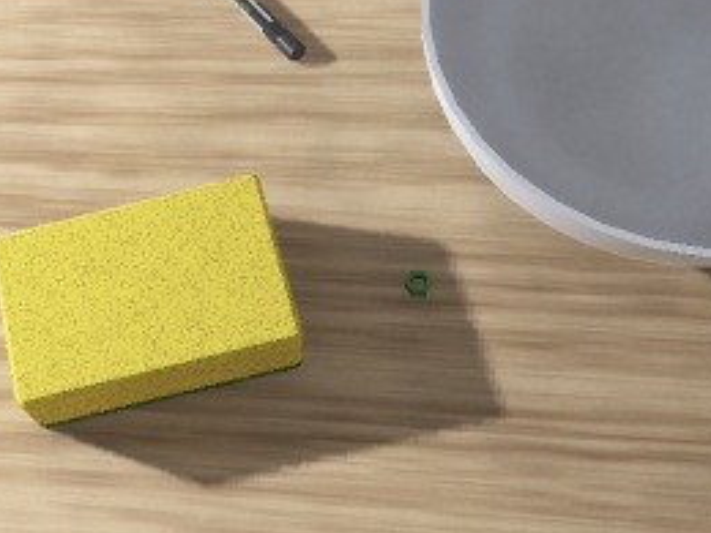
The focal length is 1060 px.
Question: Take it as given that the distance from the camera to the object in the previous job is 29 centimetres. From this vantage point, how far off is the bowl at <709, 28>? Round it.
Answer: 50 centimetres.

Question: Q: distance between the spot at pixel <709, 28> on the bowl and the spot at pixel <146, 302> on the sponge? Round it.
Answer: 27 centimetres.

